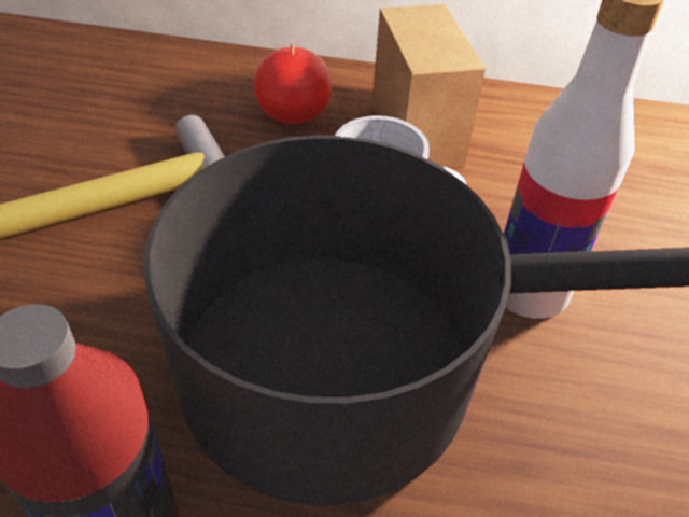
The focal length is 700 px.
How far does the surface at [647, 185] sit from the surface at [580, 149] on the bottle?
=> approx 24.8 centimeters
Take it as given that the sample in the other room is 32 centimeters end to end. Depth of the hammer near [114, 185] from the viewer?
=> 54.9 centimeters.
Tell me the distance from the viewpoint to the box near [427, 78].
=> Estimated at 54.3 centimeters.
